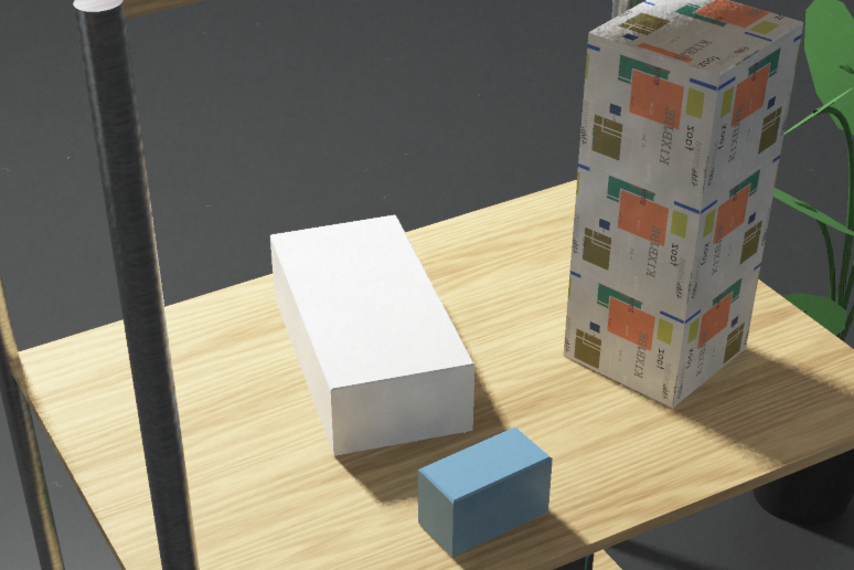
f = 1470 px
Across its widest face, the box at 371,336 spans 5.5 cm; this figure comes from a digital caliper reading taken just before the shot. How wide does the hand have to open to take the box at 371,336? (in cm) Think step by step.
Physical span = 5.5 cm (your figure)
No estimate is needed, so the answer is 5.5 cm.
